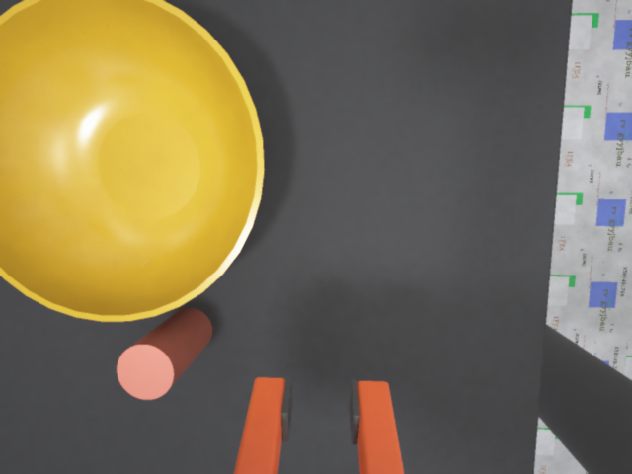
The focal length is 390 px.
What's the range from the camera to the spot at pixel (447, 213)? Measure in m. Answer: 0.226
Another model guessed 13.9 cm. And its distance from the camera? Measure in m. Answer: 0.226
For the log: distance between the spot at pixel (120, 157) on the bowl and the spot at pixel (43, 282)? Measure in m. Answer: 0.08
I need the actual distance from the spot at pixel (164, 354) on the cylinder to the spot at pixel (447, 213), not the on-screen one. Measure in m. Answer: 0.169
